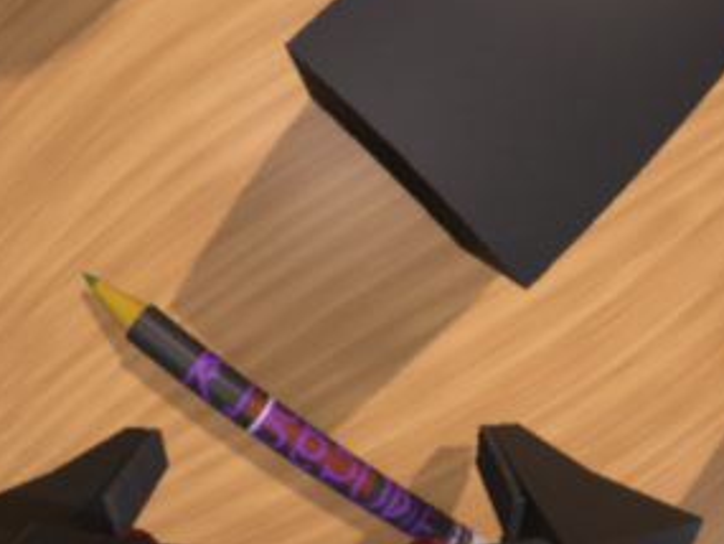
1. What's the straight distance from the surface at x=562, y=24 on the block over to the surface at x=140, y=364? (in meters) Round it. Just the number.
0.11
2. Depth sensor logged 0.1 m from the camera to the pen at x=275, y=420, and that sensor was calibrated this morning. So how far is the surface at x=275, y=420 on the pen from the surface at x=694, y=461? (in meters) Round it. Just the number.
0.13
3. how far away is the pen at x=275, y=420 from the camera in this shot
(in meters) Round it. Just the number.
0.1
